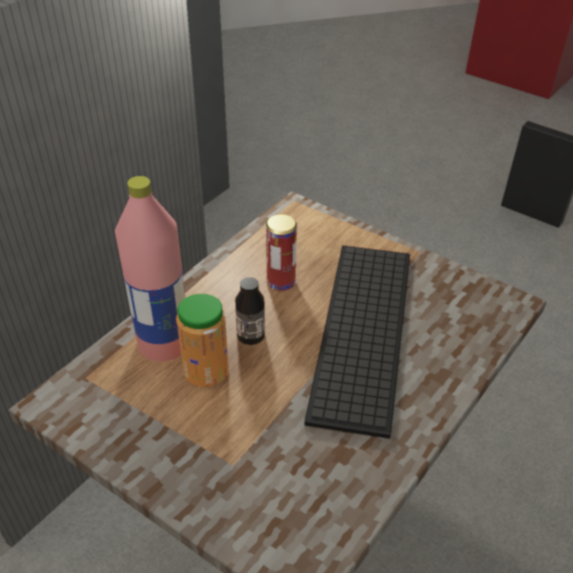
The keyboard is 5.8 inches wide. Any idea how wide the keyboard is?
5.8 inches, as you mentioned.
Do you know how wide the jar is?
3.1 inches wide.
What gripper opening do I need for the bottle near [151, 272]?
3.9 inches
